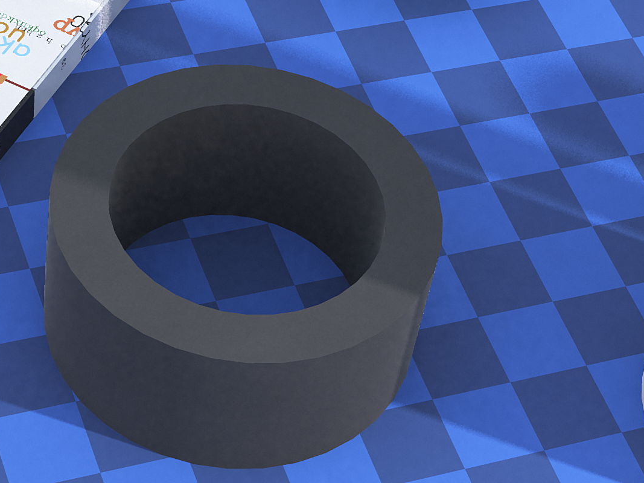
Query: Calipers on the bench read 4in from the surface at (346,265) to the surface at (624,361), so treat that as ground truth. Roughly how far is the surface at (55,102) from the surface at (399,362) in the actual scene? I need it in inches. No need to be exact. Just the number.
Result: 7
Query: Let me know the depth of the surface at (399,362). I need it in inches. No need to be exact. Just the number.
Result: 27
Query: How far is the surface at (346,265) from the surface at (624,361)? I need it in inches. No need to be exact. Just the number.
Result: 4
